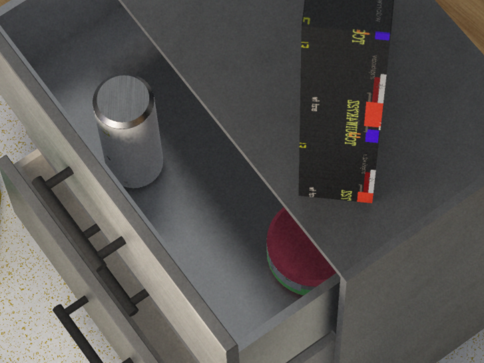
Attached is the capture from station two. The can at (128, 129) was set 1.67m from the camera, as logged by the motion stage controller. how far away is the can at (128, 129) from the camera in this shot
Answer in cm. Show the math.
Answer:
Depth ≈ 167.0 cm, as given
Answer: 167.0 cm
